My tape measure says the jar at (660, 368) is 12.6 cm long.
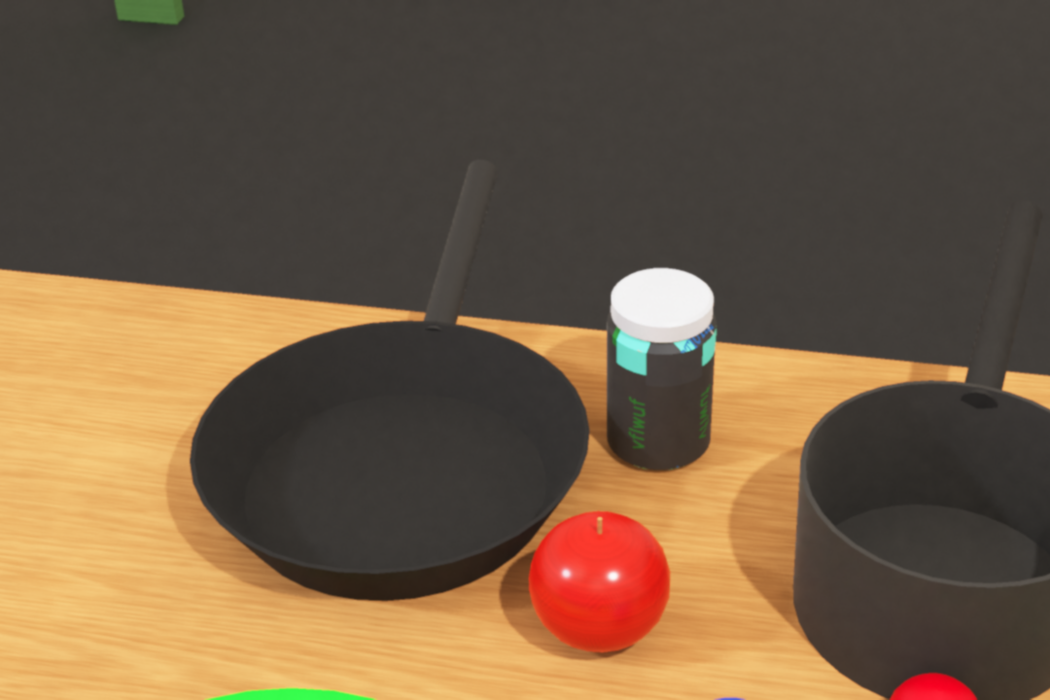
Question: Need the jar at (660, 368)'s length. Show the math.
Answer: Real size ≈ 12.6 cm, as given
There's nothing to calculate: the length is 12.6 cm.
